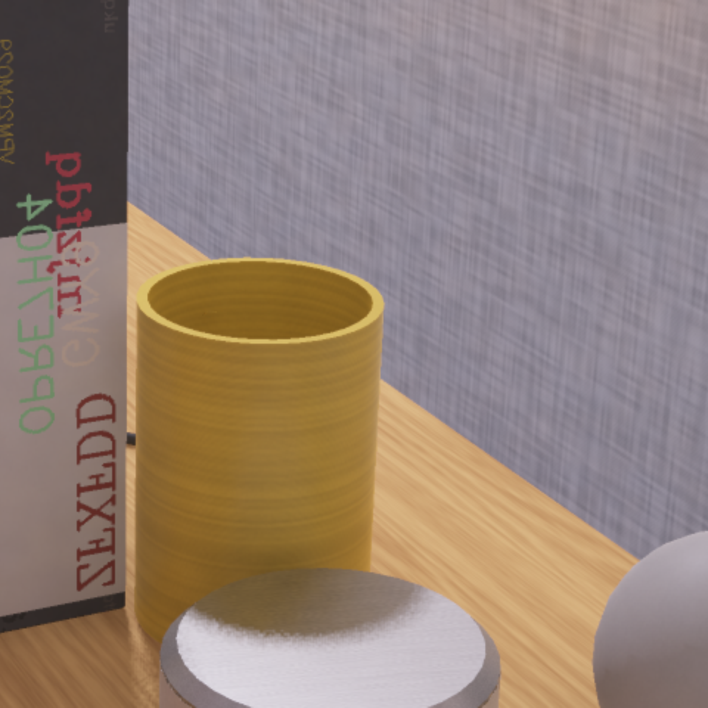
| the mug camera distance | 56.8 cm. |
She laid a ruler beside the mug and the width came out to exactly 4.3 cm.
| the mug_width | 4.3 cm. |
